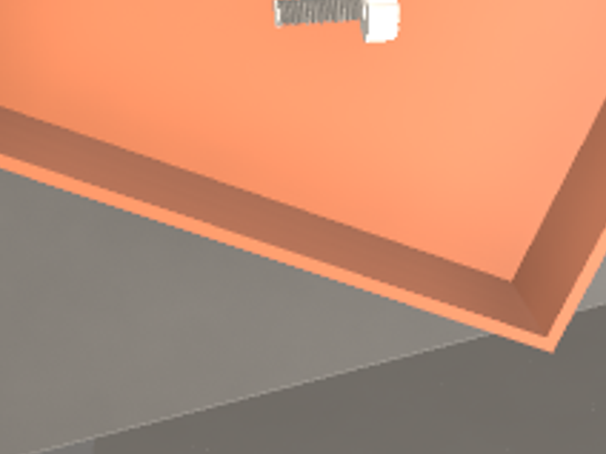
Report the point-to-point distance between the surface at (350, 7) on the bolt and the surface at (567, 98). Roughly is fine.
~0.09 m
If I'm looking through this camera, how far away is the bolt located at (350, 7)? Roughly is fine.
~0.39 m
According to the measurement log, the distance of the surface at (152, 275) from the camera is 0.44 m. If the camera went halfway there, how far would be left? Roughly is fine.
0.22 m
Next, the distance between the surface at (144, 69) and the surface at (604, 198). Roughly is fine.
~0.16 m
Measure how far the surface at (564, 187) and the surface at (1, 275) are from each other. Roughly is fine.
~0.21 m
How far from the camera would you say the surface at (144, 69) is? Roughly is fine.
~0.41 m
